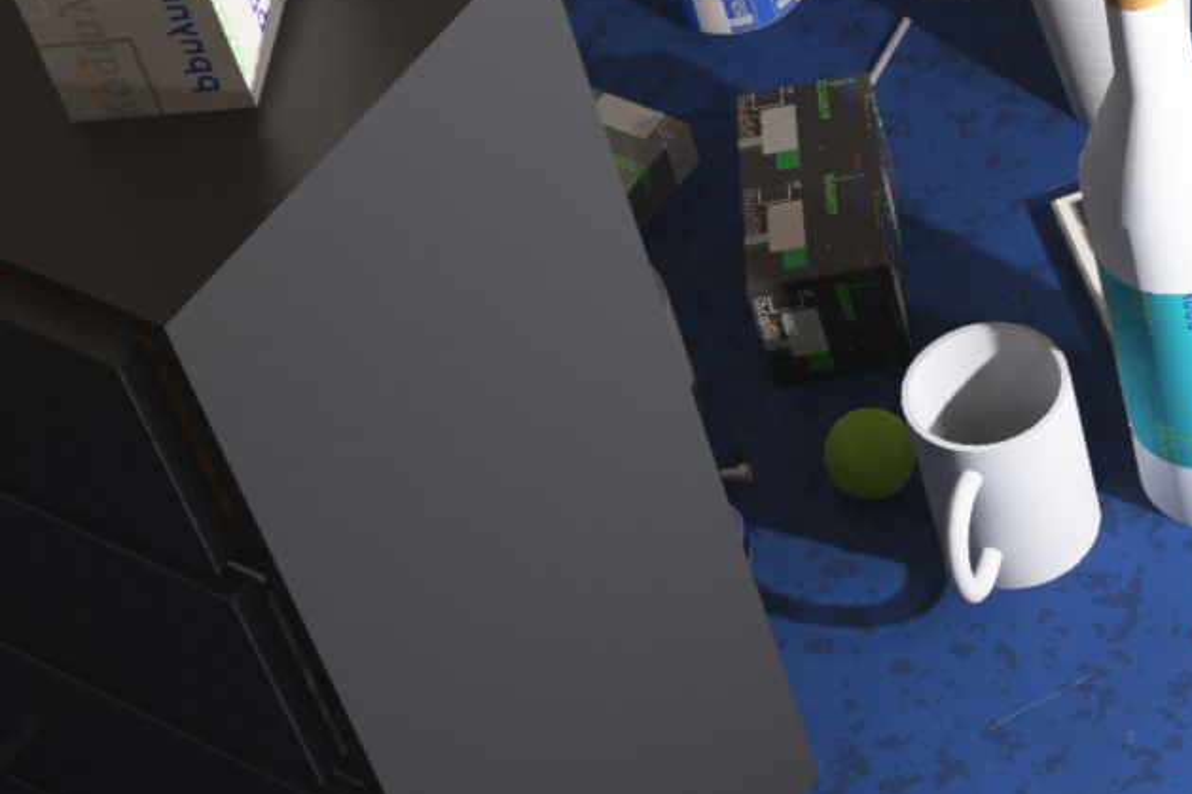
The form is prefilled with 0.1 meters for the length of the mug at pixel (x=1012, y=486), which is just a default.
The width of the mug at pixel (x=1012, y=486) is 0.07 meters.
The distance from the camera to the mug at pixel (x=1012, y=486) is 1.54 meters.
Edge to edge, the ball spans 0.04 meters.
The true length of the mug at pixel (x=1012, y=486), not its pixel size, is 0.11 meters.
